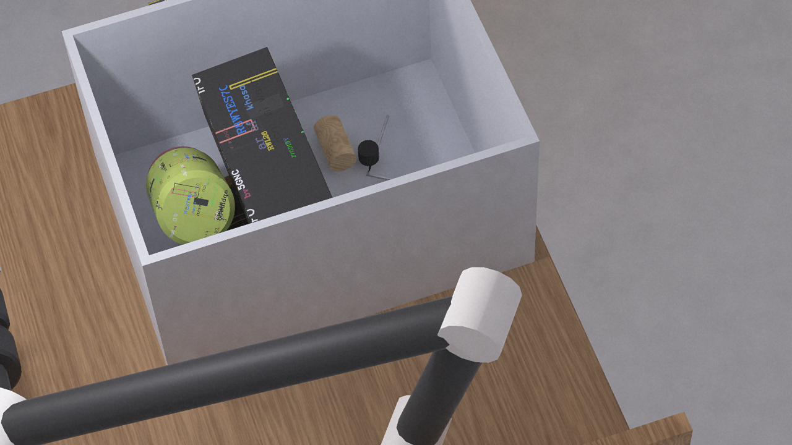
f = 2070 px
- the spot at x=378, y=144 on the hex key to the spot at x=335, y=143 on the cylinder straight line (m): 0.06
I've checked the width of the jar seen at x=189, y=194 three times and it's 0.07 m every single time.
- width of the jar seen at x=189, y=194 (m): 0.07
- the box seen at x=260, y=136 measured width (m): 0.08
